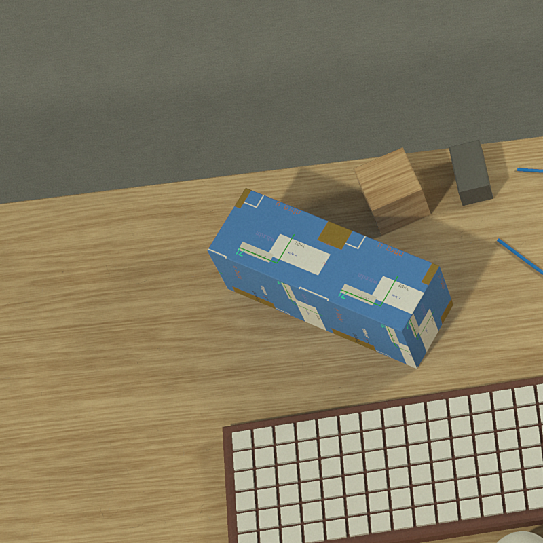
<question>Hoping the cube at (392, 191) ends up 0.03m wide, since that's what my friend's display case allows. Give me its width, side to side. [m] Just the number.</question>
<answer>0.05</answer>
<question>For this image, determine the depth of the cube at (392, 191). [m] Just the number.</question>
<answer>2.1</answer>
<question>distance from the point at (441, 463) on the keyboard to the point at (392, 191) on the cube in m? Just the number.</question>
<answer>0.25</answer>
